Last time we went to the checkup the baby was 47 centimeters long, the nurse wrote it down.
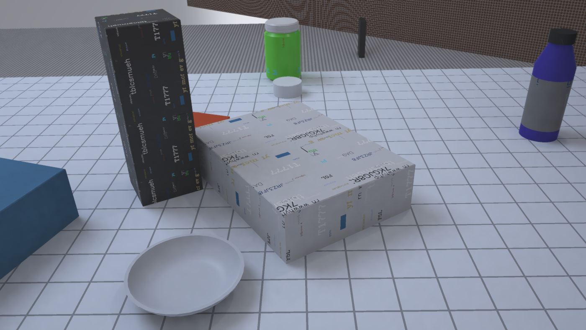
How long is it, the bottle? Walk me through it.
Distance ≈ 60.4 cm
Opposite edges: (535, 141), (565, 28)
Span in pixels = sqrt((565 - 535)^2 + (141 - 28)^2) = 117 px
Focal length ≈ 480 px
Actual span = distance * span in pixels / focal length = 60.4 * 117 / 480 = 14.7 cm
